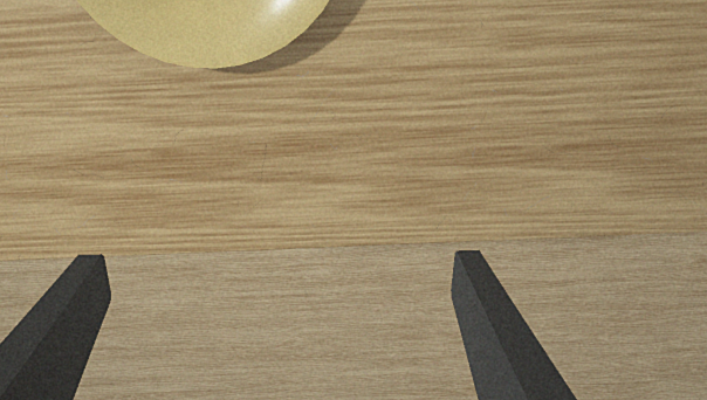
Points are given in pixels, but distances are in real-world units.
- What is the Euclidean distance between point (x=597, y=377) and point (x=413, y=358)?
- Somewhere around 50 cm.
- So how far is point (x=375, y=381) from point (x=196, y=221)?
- Approximately 141.4 cm.
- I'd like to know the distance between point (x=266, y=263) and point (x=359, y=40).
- That's roughly 122.6 cm.
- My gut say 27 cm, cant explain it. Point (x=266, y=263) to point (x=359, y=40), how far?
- 122.6 cm or so.
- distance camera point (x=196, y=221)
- Roughly 39.9 cm.
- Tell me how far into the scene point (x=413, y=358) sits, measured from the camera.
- Approximately 168.4 cm.
